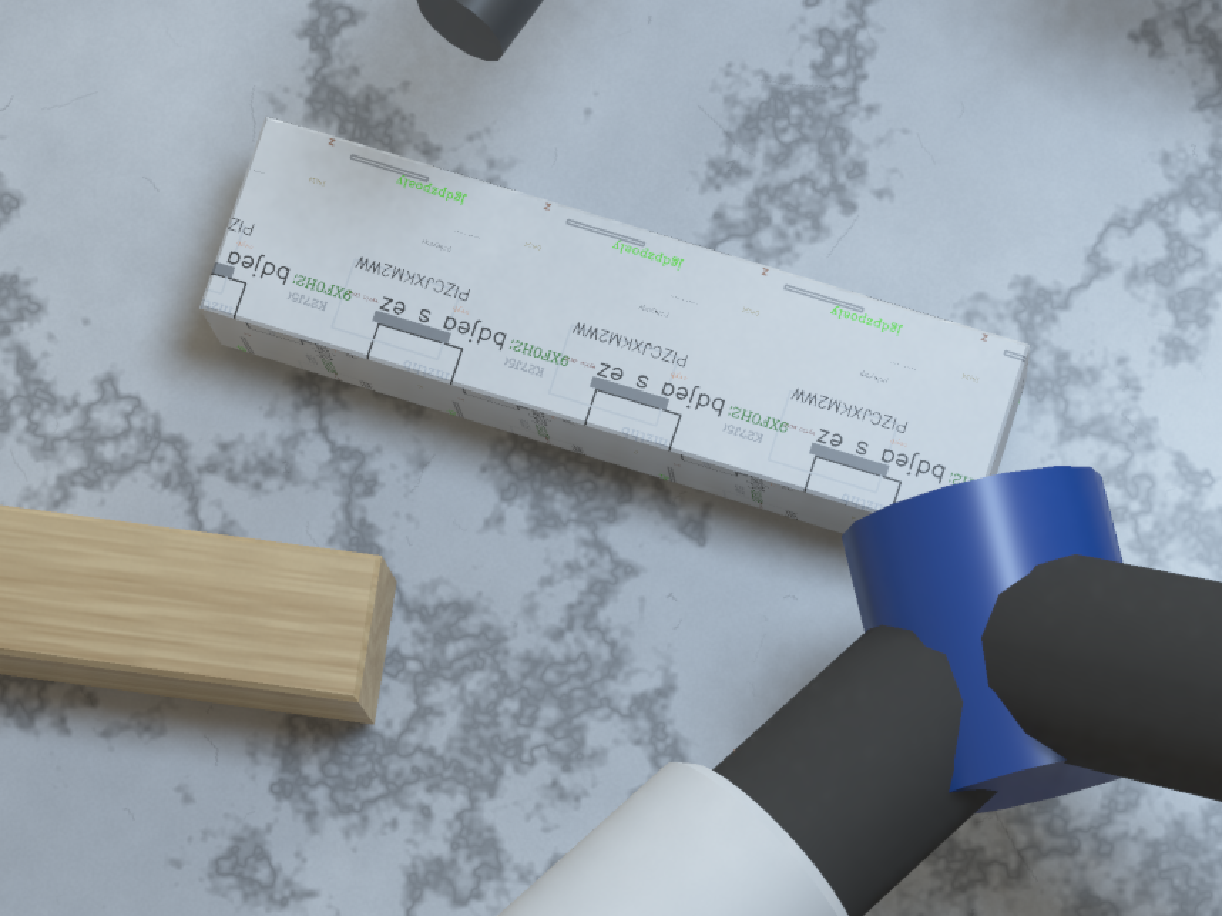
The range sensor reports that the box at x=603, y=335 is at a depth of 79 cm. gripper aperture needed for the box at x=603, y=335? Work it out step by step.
Depth = 79.0 cm (given)
Opposite edges: (580, 451), (646, 230)
Apparent size = sqrt((646 - 580)**2 + (451 - 230)**2) = 231 px
Focal length ~ 4780 px
Physical size = depth * apparent size / focal length = 79.0 * 231 / 4780 = 3.8 cm
